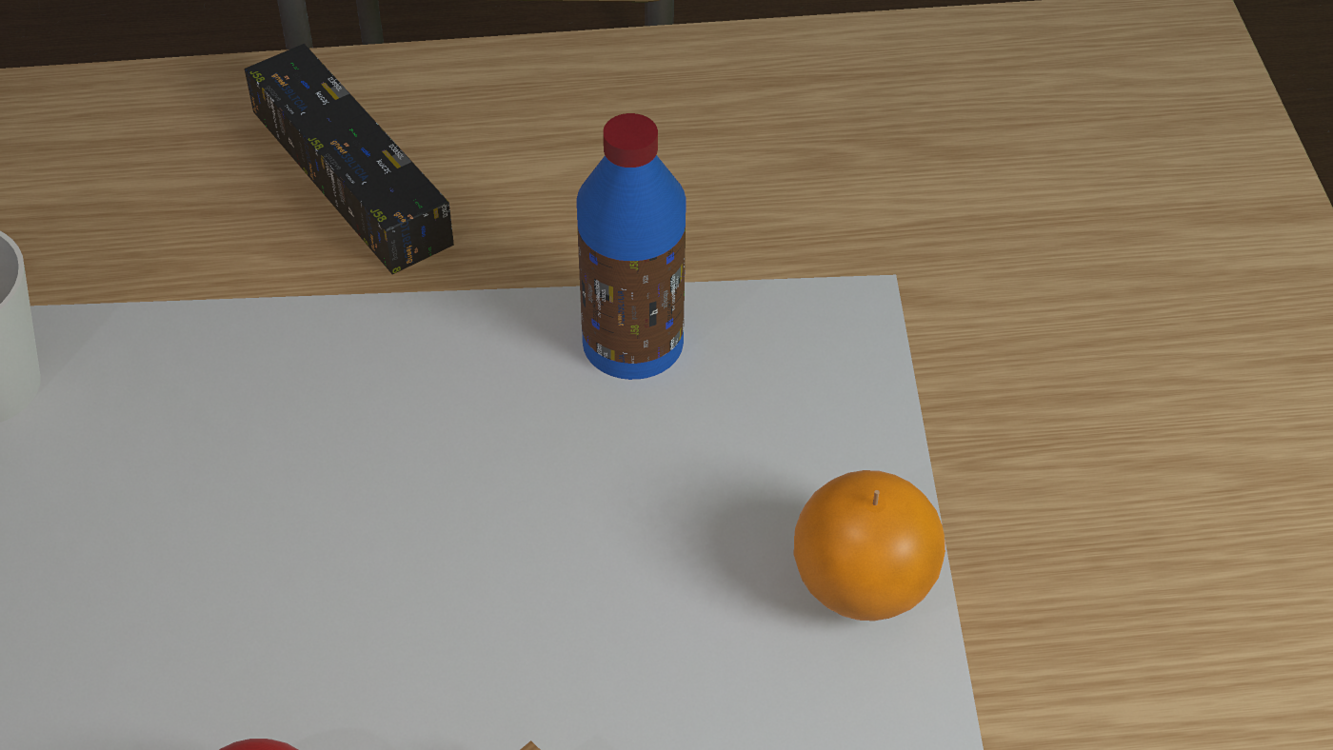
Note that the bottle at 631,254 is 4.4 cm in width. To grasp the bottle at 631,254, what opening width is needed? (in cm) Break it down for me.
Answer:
Real span = 4.4 cm (from the question)
So the width is 4.4 cm.
